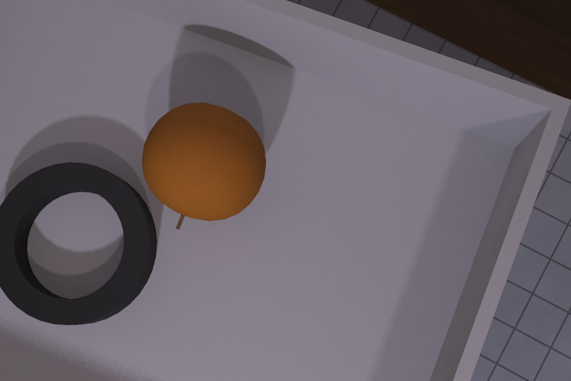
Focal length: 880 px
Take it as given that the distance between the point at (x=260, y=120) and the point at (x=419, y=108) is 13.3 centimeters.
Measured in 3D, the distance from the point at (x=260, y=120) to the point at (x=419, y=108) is 13.3 centimeters.
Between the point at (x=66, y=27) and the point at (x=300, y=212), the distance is 26.1 centimeters.
